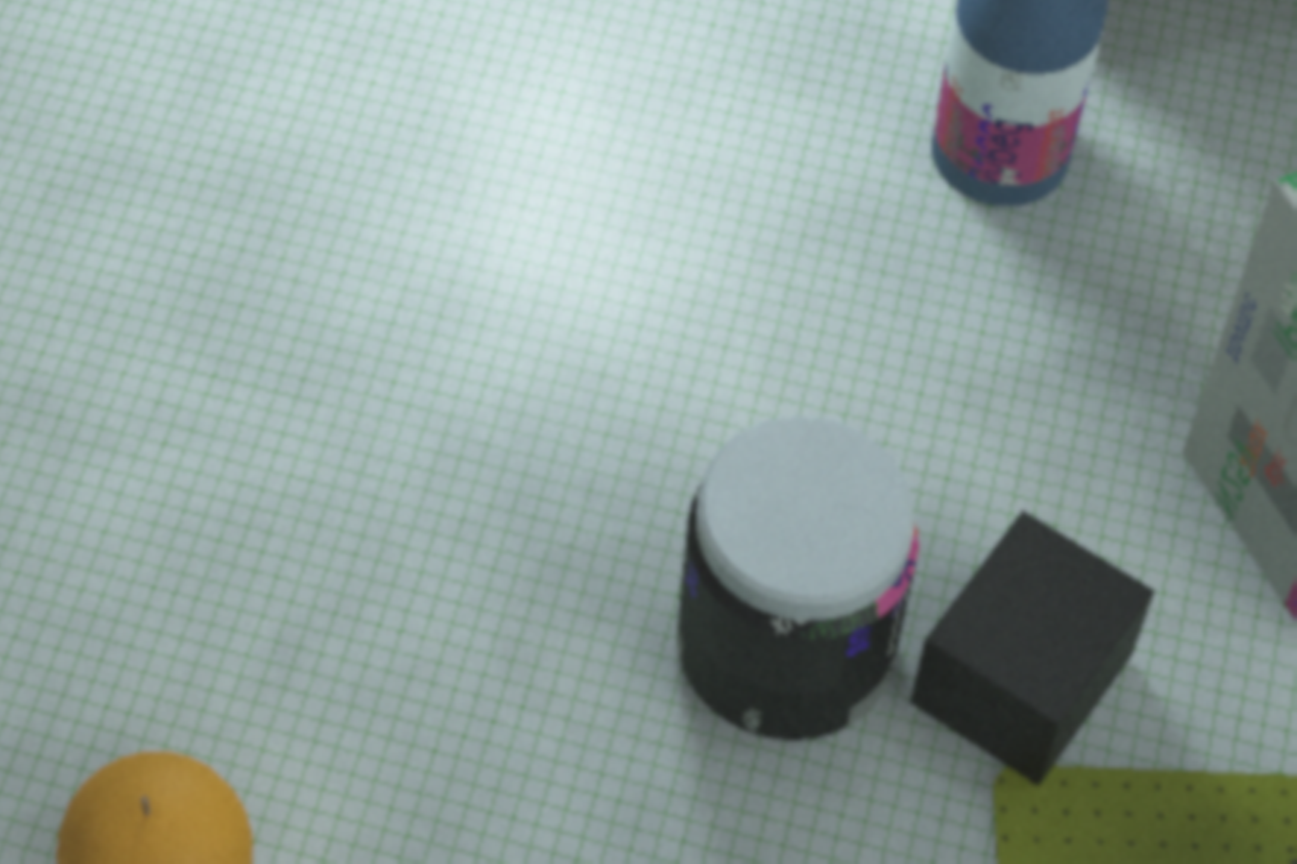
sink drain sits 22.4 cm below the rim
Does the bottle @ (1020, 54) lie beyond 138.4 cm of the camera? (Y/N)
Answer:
N
